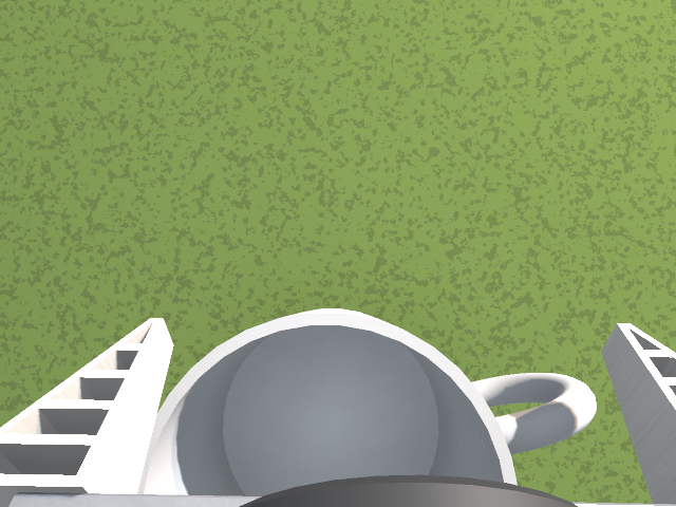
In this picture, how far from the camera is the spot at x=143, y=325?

The distance between the lens and the spot at x=143, y=325 is 11.8 centimeters.

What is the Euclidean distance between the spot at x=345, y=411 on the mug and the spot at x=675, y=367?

Between the spot at x=345, y=411 on the mug and the spot at x=675, y=367, the distance is 11.7 centimeters.

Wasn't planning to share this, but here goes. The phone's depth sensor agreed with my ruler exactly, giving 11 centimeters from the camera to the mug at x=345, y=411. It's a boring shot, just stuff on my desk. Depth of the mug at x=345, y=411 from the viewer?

The z-distance from the camera to the mug at x=345, y=411 is 11 centimeters.

